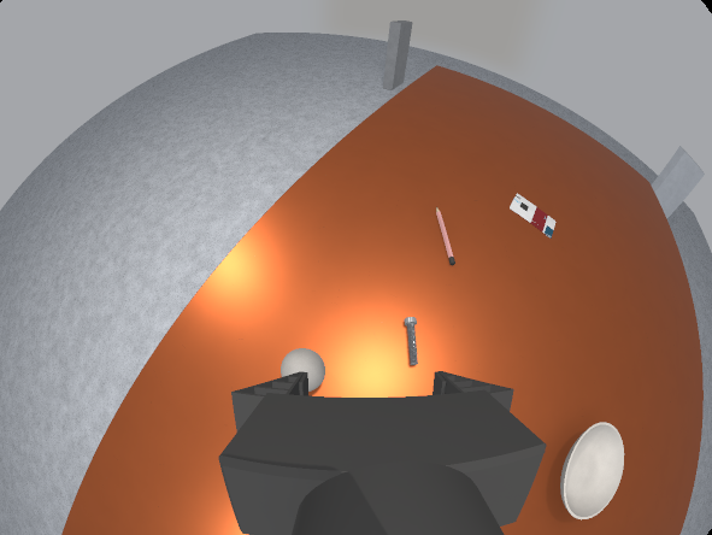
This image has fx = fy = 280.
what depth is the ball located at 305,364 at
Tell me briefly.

21 centimetres from the camera.

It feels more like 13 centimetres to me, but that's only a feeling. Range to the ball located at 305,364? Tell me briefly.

Somewhere near 21 centimetres.

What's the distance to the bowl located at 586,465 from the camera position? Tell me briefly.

It's about 18 centimetres away.

